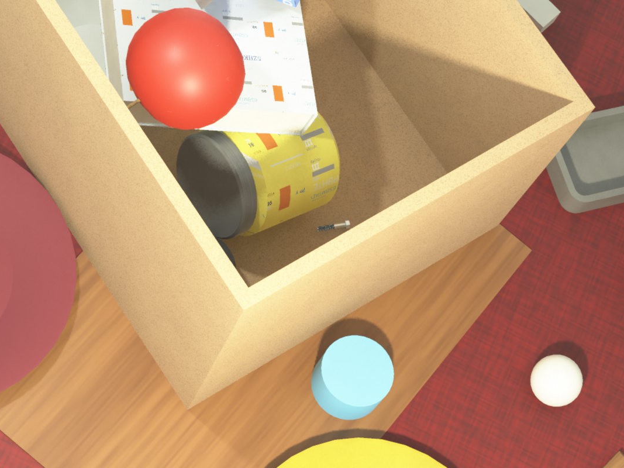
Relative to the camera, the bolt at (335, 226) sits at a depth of 1.49 meters.
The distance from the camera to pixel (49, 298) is 1.41 meters.
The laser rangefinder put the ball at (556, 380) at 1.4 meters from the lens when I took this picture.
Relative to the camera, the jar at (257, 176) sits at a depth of 1.34 meters.
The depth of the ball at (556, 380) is 1.4 meters.
